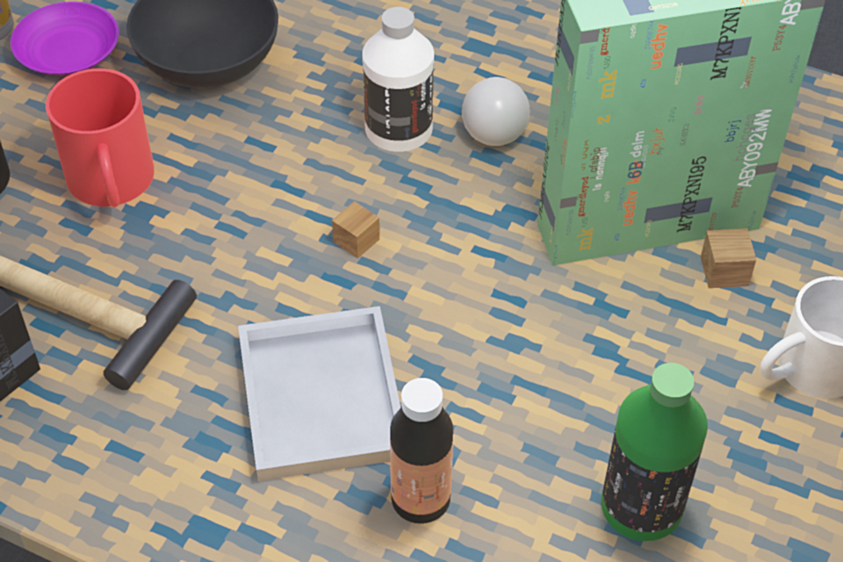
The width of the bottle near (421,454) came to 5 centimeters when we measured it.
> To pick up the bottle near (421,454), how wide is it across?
5 centimeters.
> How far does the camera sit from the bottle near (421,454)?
Approximately 114 centimeters.
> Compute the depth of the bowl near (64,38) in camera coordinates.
Approximately 160 centimeters.
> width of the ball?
Approximately 7 centimeters.
